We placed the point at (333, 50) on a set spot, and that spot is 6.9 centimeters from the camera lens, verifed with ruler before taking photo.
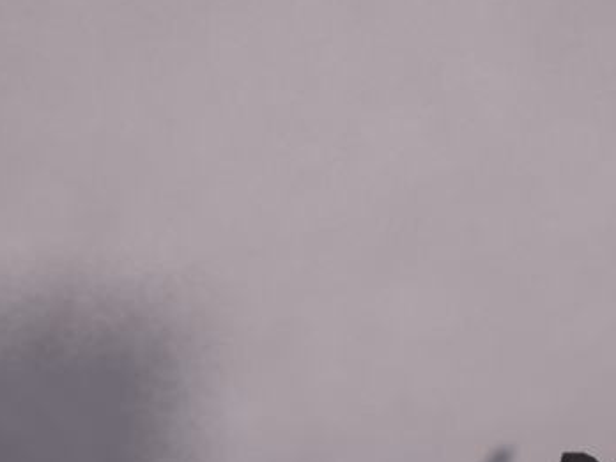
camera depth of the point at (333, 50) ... 6.9 centimeters.
